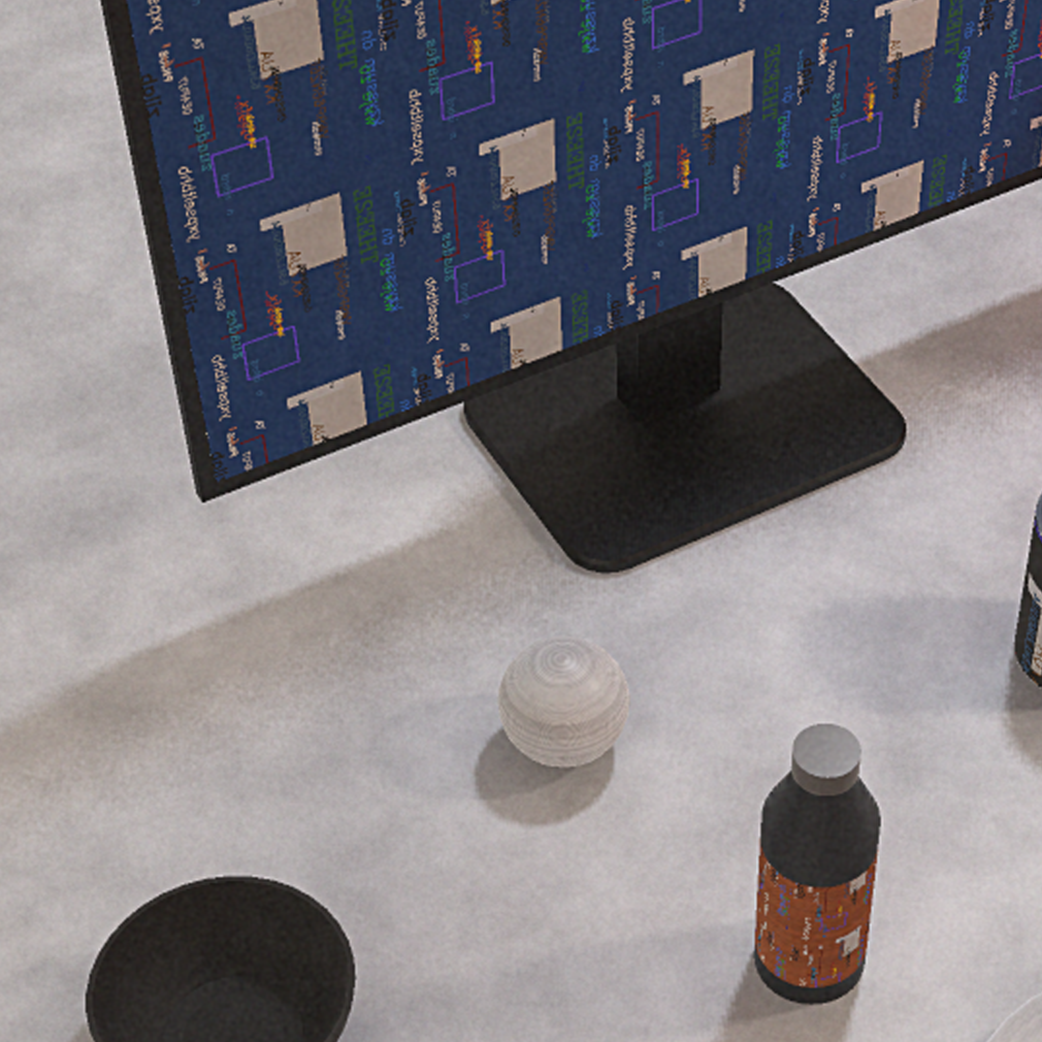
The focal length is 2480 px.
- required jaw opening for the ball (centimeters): 6.4
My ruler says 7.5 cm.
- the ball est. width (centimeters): 7.5
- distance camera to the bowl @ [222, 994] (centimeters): 137.9
